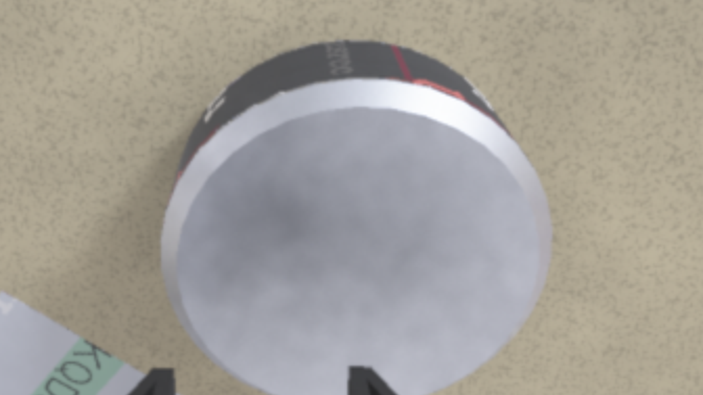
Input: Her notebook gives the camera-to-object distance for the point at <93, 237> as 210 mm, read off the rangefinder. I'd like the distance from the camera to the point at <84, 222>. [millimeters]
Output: 207
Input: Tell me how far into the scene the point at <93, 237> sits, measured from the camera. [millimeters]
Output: 210
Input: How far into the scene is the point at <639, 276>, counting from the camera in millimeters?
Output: 232
